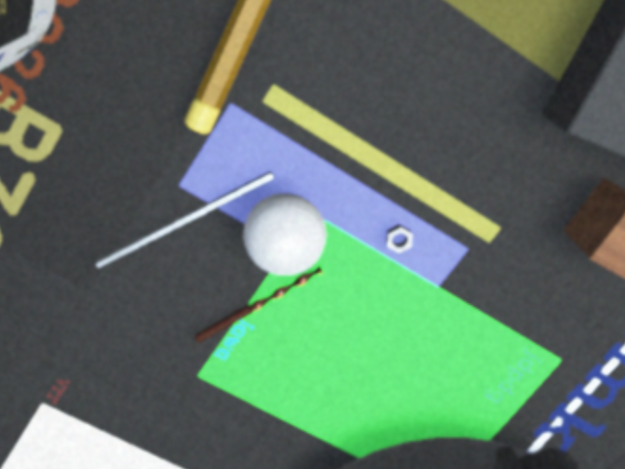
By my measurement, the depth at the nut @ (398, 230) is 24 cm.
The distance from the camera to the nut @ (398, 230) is 24 cm.
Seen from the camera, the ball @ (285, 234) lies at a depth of 21.5 cm.
